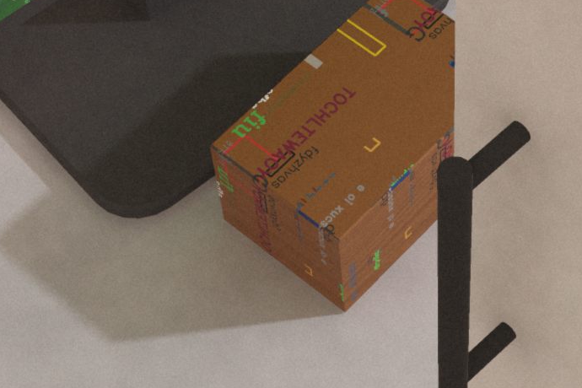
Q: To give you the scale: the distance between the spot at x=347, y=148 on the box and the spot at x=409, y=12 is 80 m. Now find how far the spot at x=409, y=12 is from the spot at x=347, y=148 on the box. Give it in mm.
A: That 80 m doesn't fit this picture. I'd estimate 80 millimetres.
